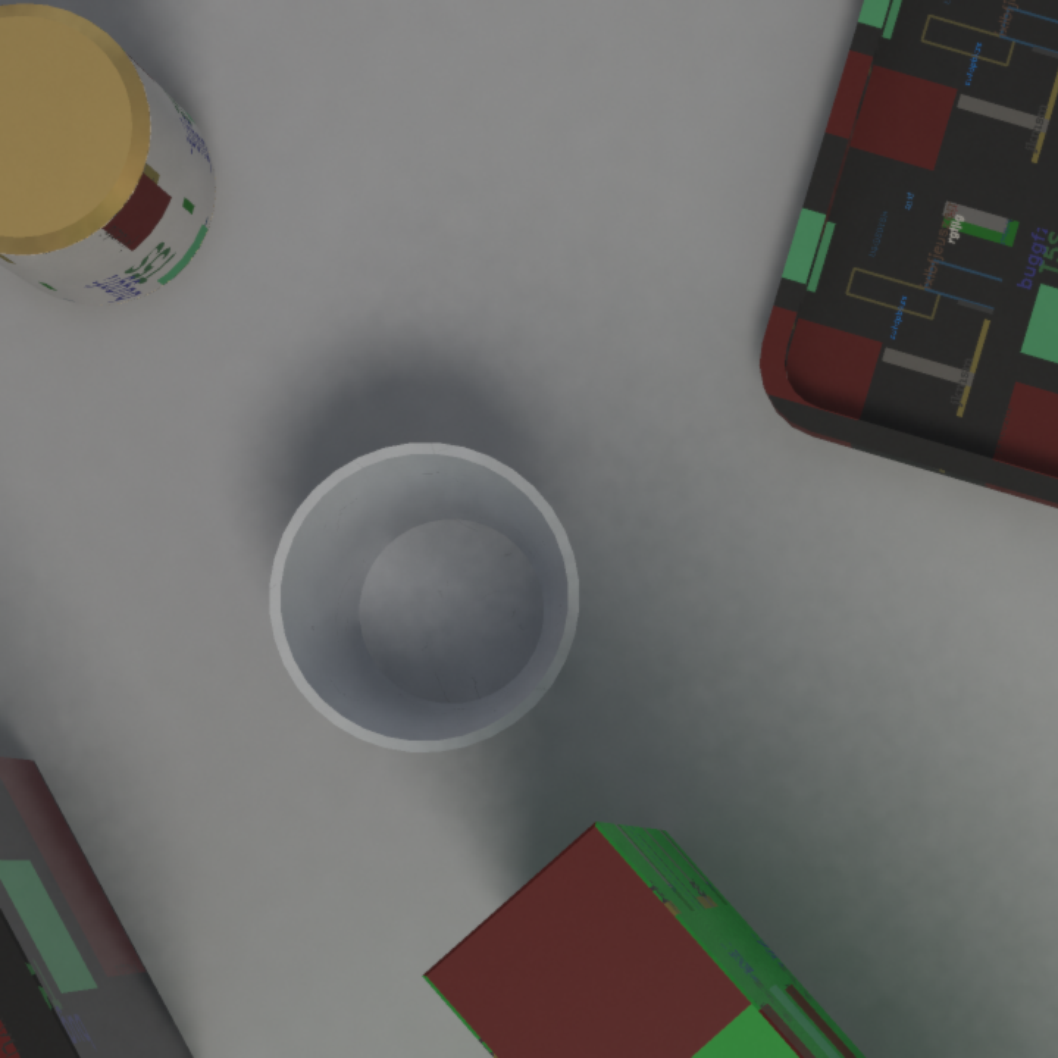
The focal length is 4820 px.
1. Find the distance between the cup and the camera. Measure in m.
Relative to the camera, the cup sits at a depth of 1.36 metres.
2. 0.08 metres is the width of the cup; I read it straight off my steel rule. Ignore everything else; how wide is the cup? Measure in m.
Width-wise, the cup comes in at 0.08 metres.
